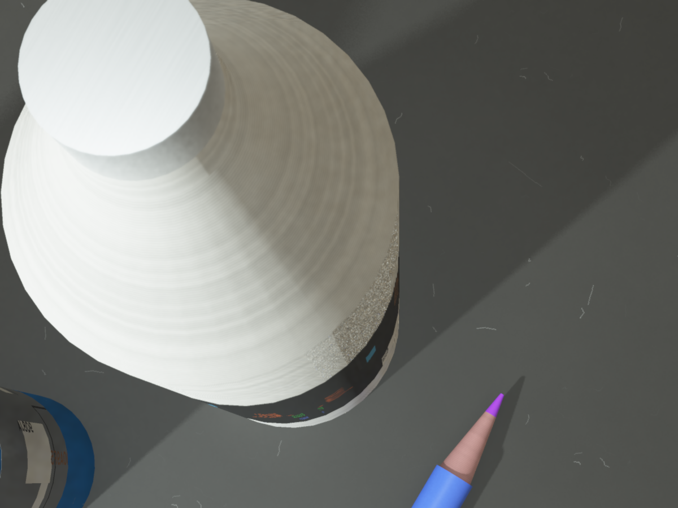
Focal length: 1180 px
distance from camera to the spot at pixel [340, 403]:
42.3 centimeters
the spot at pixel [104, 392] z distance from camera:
48.6 centimeters
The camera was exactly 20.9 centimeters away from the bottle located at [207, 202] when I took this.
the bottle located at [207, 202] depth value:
20.9 centimeters
